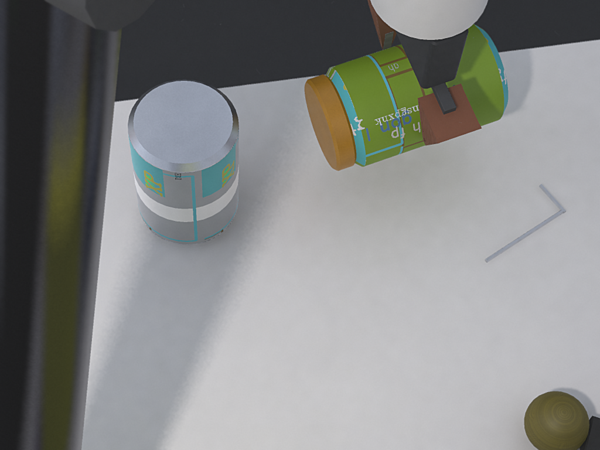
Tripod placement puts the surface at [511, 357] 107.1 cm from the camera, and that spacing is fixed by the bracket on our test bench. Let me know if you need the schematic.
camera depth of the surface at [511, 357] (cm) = 107.1
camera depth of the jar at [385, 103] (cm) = 103.8
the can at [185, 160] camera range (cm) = 99
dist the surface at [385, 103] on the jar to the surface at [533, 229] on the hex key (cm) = 20.6
